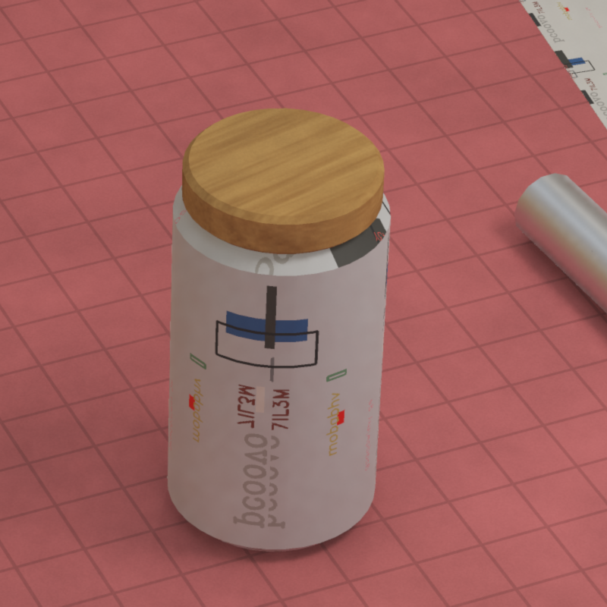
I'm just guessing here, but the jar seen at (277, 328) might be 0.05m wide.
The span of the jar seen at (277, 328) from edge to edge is 0.07m.
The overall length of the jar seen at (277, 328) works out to 0.15m.
